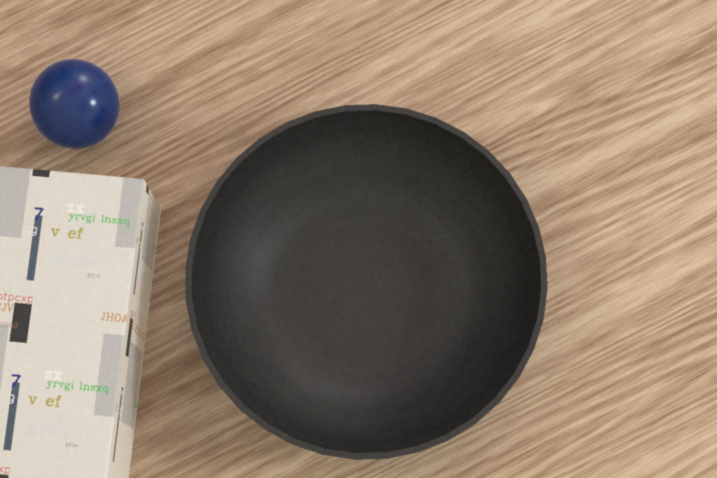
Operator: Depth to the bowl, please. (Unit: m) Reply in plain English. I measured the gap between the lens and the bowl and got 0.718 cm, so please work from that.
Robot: About 0.718 meters, going by the photo. Is 0.718 cm a typo?
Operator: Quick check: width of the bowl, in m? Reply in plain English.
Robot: I'd put it at 0.169 meters.
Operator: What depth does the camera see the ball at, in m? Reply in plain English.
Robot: 0.695 meters or so.
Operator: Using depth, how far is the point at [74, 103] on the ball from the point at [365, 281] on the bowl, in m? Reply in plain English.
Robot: roughly 0.165 meters
